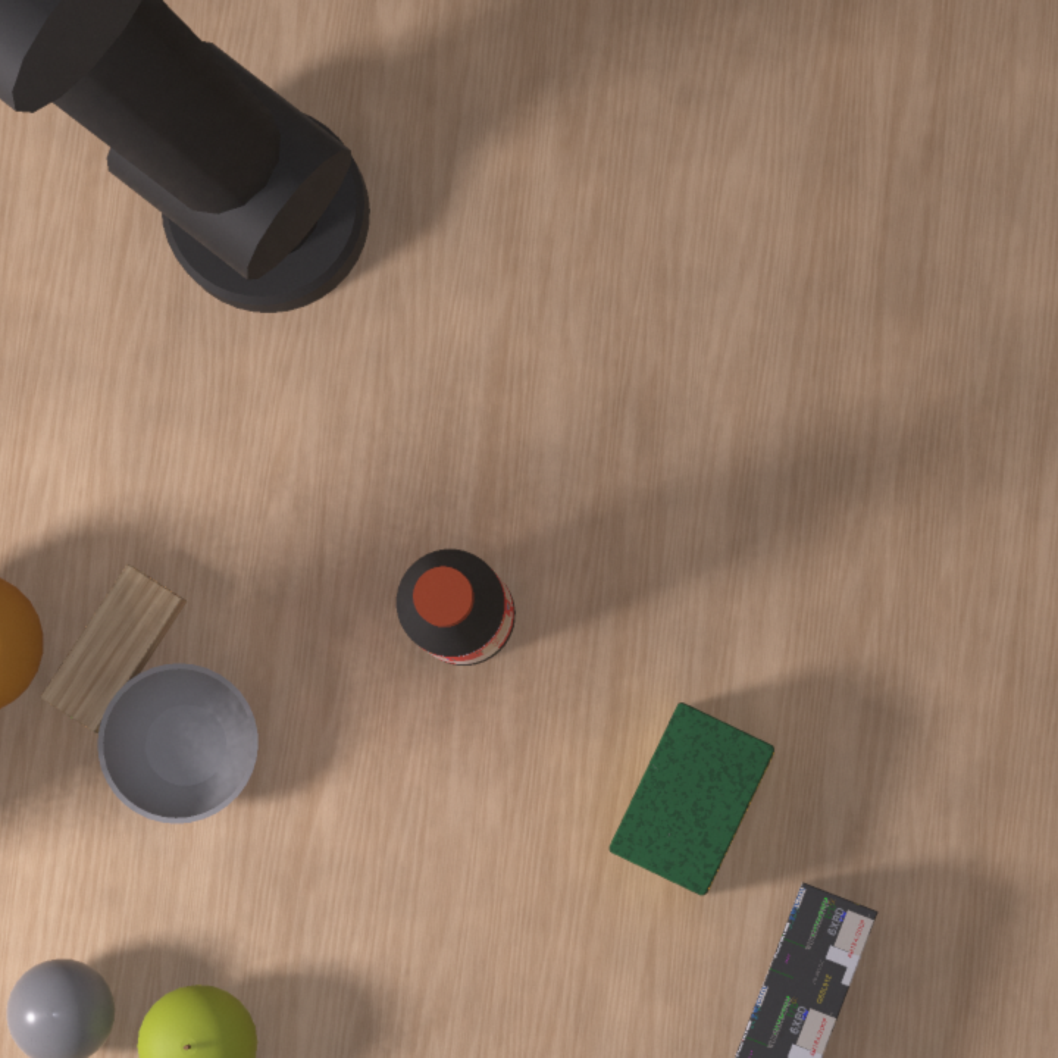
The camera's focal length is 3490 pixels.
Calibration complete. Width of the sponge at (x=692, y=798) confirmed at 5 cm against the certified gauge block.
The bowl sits 166 cm from the camera.
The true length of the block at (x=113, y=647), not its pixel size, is 8 cm.
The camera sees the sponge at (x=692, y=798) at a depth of 163 cm.
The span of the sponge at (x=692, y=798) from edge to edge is 5 cm.
